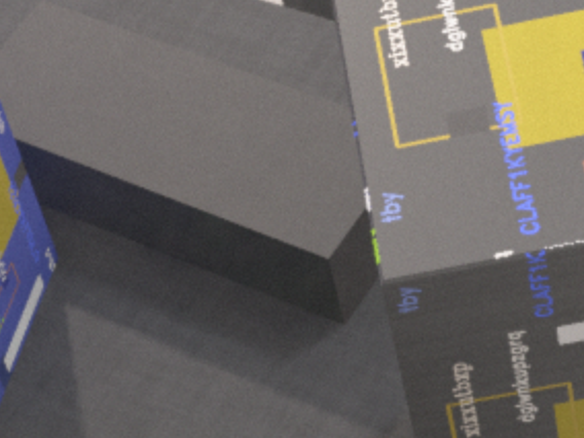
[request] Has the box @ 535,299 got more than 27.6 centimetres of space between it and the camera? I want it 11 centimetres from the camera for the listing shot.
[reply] yes
